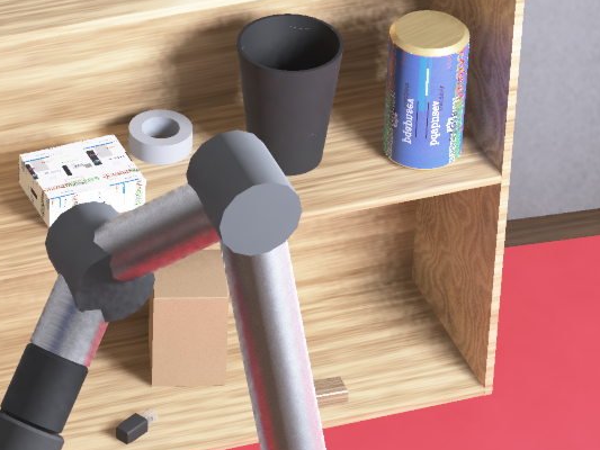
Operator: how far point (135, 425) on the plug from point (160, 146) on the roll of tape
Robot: 0.25 meters
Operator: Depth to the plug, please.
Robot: 3.48 meters
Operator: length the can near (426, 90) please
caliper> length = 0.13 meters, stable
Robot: 0.13 meters
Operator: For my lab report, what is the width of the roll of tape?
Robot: 0.05 meters
